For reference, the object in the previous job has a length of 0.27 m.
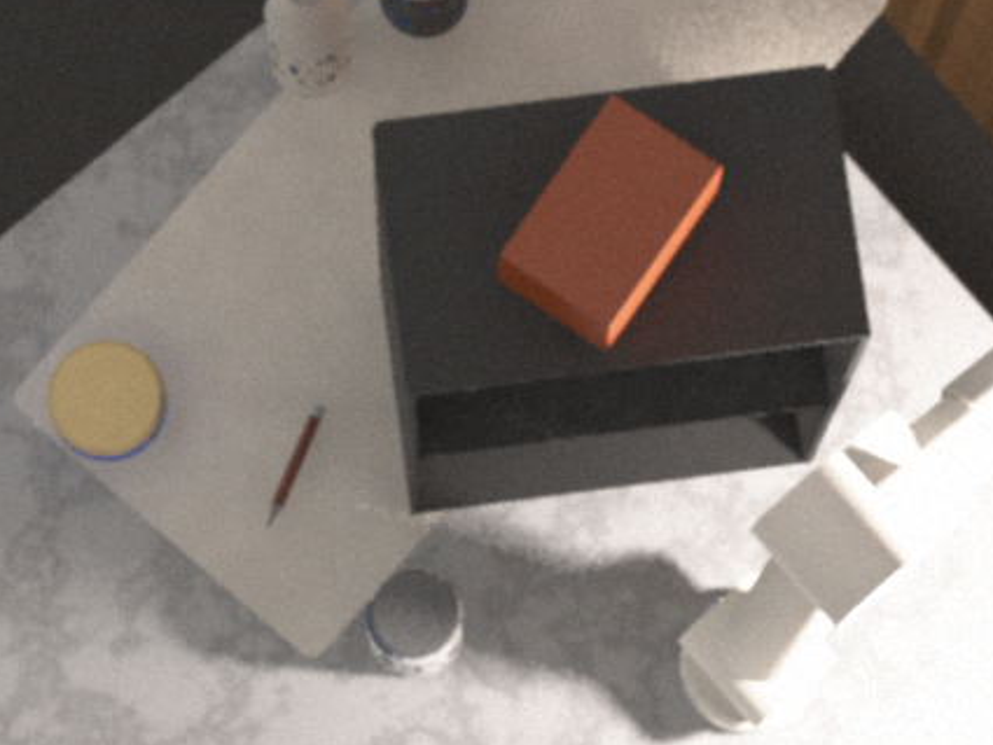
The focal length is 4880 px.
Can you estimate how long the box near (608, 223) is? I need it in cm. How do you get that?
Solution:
Distance ≈ 299.9 cm
Endpoints: (547, 310), (670, 133)
Span in pixels = sqrt((670 - 547)^2 + (310 - 133)^2) = 216 px
Actual span = distance * span in pixels / focal length = 299.9 * 216 / 4880 = 13.3 cm
